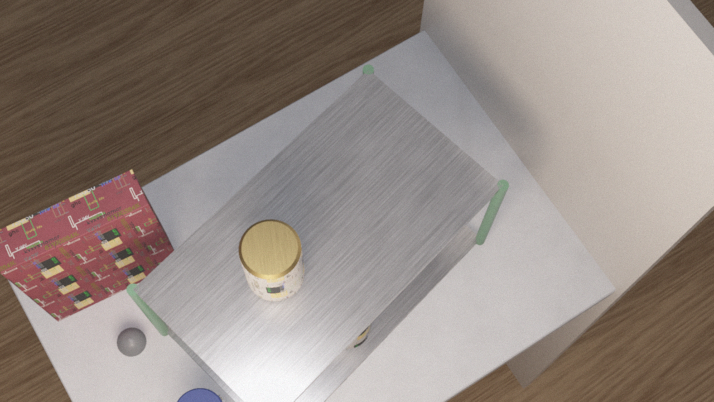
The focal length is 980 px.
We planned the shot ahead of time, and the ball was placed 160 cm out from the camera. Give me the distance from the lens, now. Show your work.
Distance from the camera = 160.0 cm (your figure)
So the depth is 160.0 cm.
